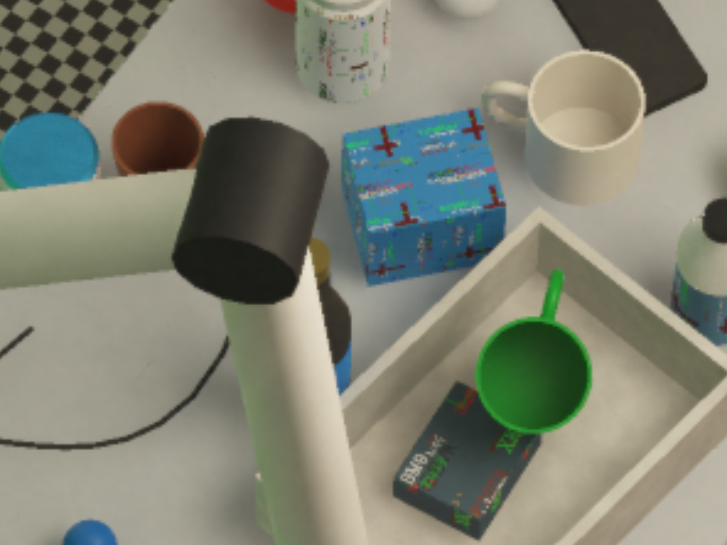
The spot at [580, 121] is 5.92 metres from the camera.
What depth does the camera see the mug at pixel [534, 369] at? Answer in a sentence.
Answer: The range from the camera to the mug at pixel [534, 369] is 5.69 metres.
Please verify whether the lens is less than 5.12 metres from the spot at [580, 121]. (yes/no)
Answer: No.
